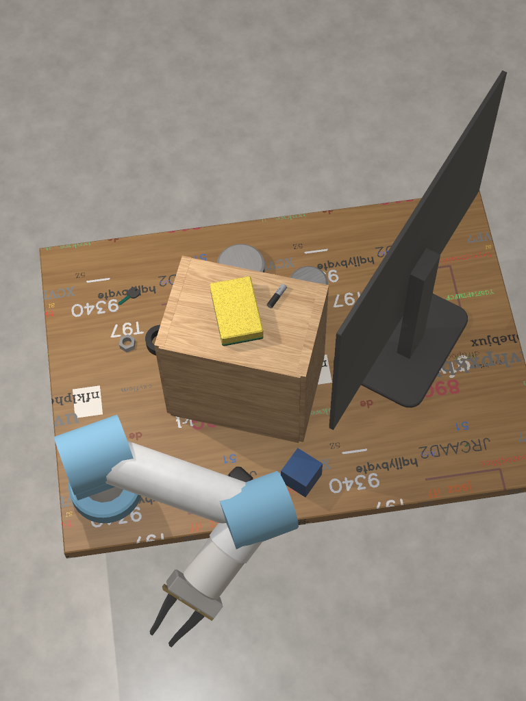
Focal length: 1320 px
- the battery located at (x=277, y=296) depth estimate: 2.07 metres
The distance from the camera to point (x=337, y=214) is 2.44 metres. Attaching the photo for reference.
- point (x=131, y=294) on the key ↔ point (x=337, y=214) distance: 0.41 metres
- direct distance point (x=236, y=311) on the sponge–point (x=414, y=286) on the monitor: 0.29 metres
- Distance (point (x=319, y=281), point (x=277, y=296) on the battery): 0.19 metres
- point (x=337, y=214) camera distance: 2.44 metres
